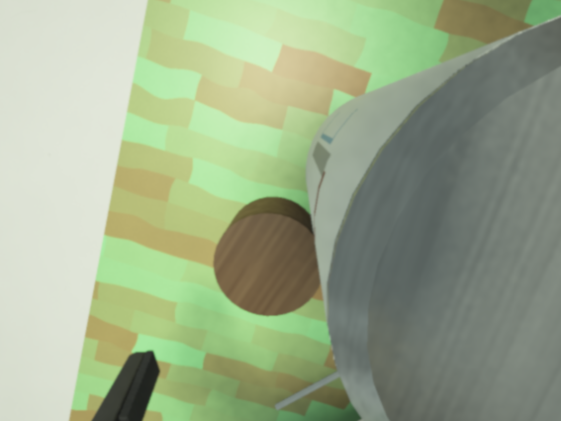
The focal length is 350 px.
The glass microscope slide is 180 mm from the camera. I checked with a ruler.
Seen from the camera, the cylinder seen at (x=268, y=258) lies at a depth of 135 mm.
